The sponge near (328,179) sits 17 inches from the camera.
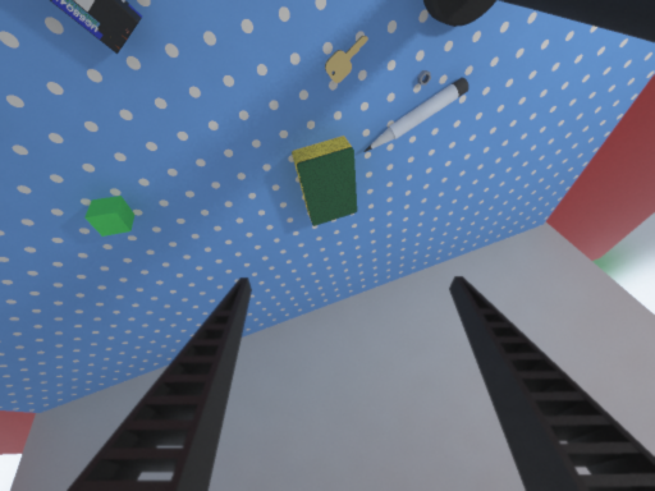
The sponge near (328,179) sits 17 inches from the camera.
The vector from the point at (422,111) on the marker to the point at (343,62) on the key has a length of 6 inches.
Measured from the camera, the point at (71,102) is 12 inches away.
